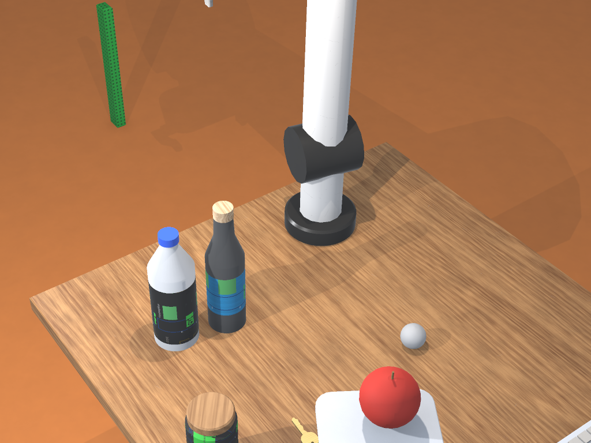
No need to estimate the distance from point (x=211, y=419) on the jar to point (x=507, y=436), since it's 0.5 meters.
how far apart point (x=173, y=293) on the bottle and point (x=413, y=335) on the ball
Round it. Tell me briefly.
From point (x=173, y=293) on the bottle to point (x=413, y=335) on the ball it is 0.4 meters.
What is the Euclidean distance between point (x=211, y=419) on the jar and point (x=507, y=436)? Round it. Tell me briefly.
The vector from point (x=211, y=419) on the jar to point (x=507, y=436) has a length of 0.5 meters.
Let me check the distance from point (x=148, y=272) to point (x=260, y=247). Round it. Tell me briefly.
From point (x=148, y=272) to point (x=260, y=247) it is 0.4 meters.
